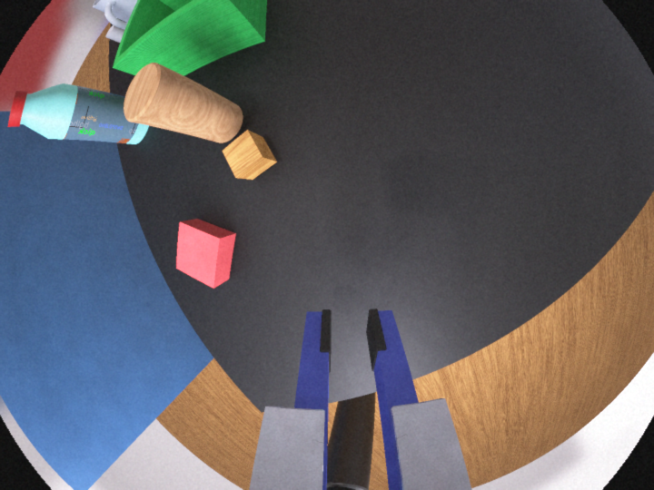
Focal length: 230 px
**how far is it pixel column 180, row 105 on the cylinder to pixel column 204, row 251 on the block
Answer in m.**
~0.107 m

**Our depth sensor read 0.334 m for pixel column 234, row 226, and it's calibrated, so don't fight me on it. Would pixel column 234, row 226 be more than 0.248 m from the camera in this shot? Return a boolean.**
True

